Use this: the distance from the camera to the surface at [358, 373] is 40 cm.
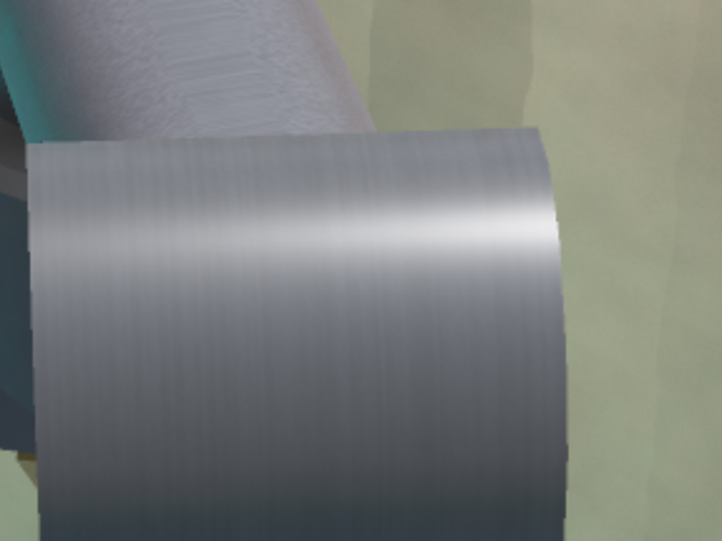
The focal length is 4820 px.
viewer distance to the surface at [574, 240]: 83.6 cm
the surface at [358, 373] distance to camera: 40 cm
